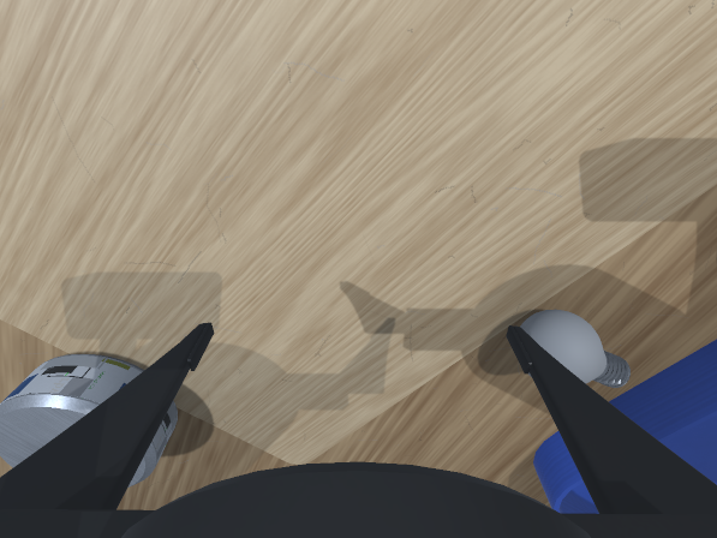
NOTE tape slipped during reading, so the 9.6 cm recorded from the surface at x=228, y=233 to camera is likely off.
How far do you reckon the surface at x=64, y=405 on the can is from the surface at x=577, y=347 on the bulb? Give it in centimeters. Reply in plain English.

The segment joining the surface at x=64, y=405 on the can and the surface at x=577, y=347 on the bulb has a length of 24.5 cm.

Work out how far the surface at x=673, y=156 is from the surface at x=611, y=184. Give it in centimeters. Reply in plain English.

Straight-line distance, the surface at x=673, y=156 to the surface at x=611, y=184: 2.5 cm.

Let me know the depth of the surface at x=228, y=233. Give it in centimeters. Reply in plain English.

The surface at x=228, y=233 has a depth from the camera of 16.8 cm.

